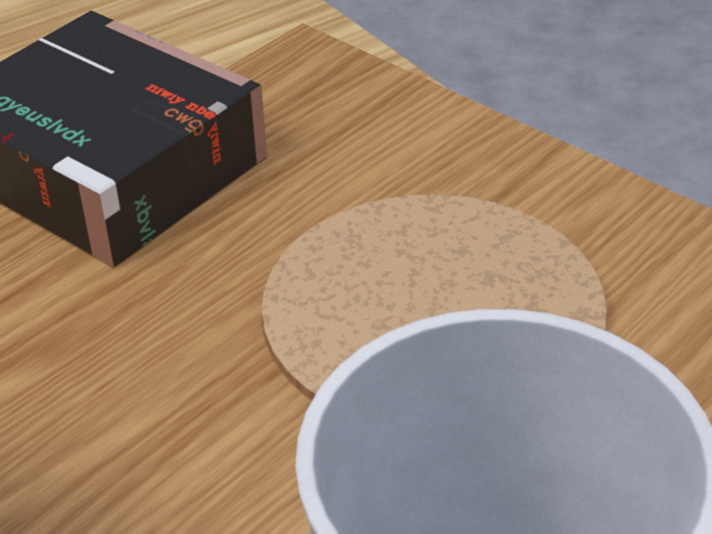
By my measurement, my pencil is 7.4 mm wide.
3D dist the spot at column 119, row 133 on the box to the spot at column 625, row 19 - 1723 mm
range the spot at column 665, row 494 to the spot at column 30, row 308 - 217 mm
